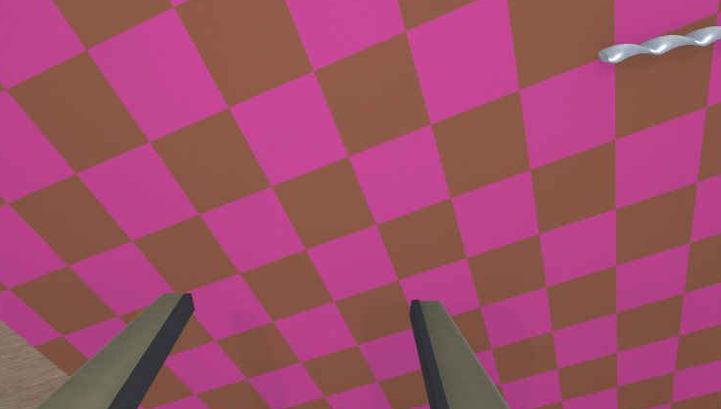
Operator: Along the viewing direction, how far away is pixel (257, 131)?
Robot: 8.6 centimetres
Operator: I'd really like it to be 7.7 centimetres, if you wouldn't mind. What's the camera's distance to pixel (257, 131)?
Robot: 8.6 centimetres
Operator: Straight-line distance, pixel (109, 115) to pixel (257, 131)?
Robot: 3.7 centimetres
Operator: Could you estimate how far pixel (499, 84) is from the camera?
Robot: 8.6 centimetres
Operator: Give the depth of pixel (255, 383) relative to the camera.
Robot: 13.1 centimetres
